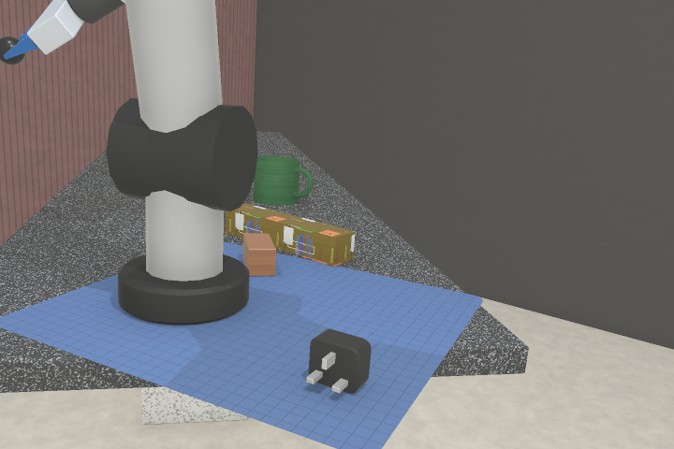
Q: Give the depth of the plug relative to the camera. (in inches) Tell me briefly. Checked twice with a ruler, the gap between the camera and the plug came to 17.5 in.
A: The plug has a depth from the camera of 17.5 in.
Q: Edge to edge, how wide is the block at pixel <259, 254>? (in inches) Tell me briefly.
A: In reality, the block at pixel <259, 254> is 1.5 in wide.
